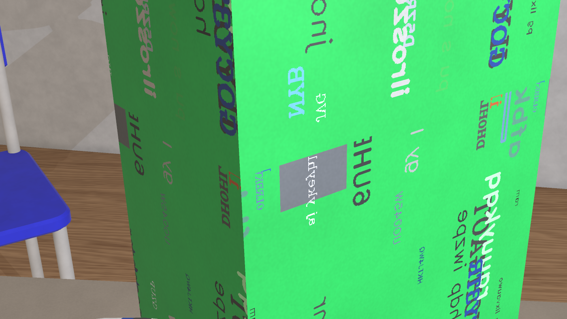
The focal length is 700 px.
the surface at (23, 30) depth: 270 cm
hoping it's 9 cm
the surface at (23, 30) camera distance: 270 cm
